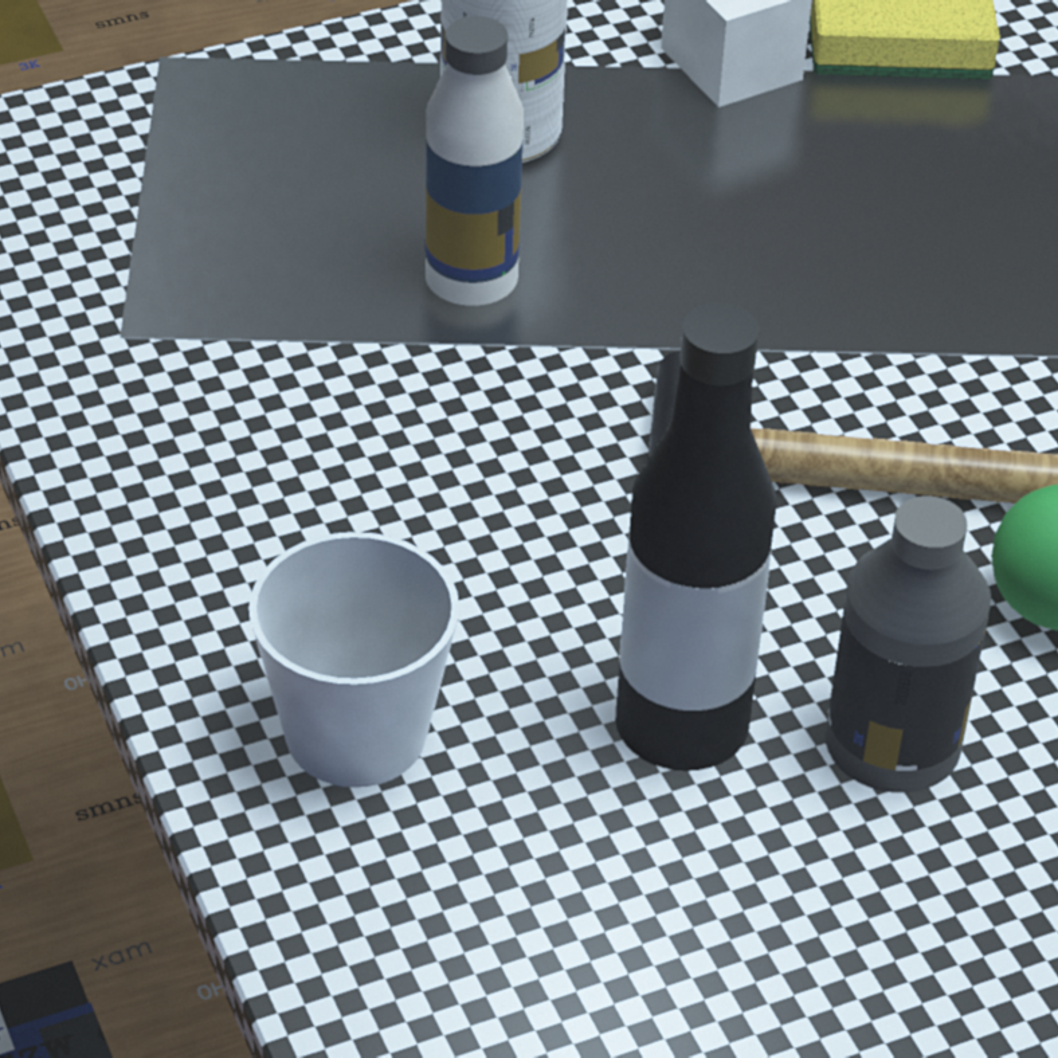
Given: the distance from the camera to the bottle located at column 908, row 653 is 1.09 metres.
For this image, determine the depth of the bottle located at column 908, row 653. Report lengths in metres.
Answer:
Using the given value, 1.09 metres.
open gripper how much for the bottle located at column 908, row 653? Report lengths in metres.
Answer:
0.05 metres
